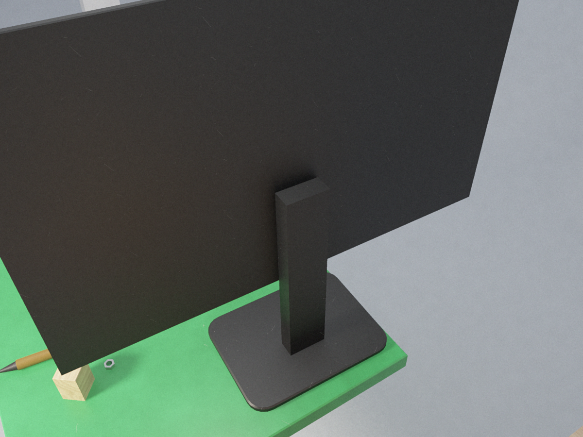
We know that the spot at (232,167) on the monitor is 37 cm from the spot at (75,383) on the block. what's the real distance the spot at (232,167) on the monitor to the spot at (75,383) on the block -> 37 cm
